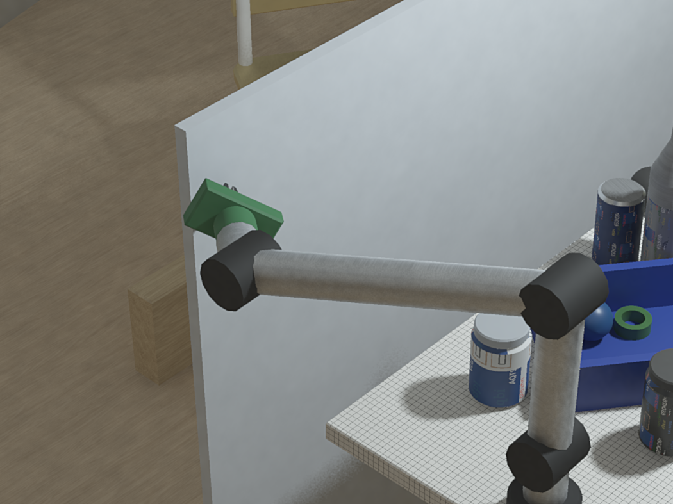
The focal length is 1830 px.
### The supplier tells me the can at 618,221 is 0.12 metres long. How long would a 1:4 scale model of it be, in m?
0.03 metres

